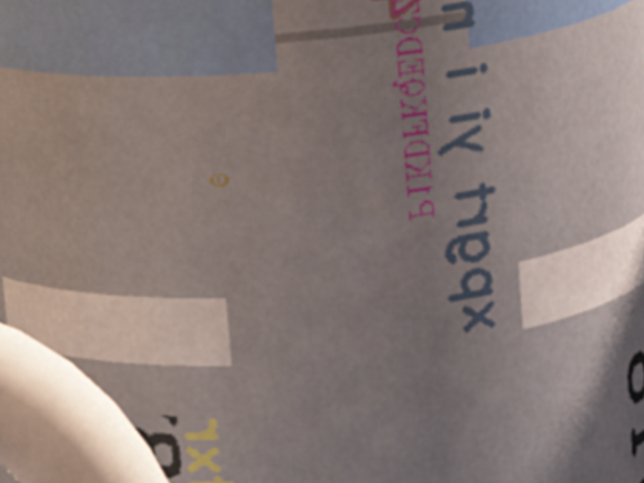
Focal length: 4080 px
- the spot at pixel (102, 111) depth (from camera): 39.2 centimetres
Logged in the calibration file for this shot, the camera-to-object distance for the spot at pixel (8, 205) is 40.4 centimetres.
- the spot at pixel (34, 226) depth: 40.2 centimetres
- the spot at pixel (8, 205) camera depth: 40.4 centimetres
